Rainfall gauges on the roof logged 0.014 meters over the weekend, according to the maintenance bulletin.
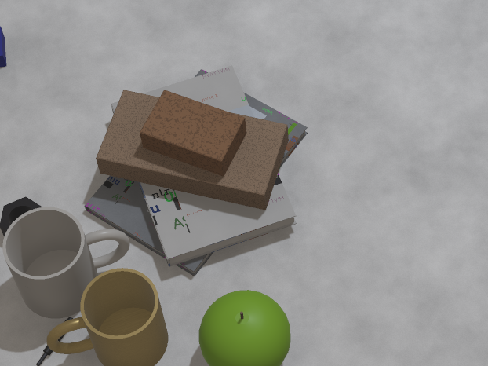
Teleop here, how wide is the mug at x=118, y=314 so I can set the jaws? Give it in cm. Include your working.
Distance ≈ 123.5 cm
Edges: (80, 305), (167, 335)
Size in pixels = √((167 - 80)² + (335 - 305)²) = 92 px
Focal length ≈ 1400 px
Real size = distance · size in pixels / focal length = 123.5 · 92 / 1400 = 8.1 cm
